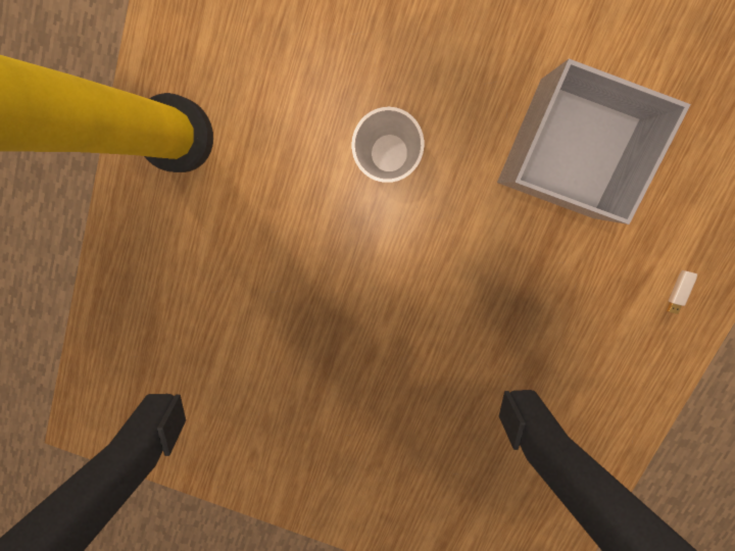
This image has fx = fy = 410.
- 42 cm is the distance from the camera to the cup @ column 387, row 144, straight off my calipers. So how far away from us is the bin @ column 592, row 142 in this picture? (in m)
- The camera is 0.407 meters from the bin @ column 592, row 142.
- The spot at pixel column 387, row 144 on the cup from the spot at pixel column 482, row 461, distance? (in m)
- Straight line: 0.388 meters.
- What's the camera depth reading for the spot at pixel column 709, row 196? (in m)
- The camera is 0.413 meters from the spot at pixel column 709, row 196.
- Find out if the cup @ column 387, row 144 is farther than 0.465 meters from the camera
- Nope
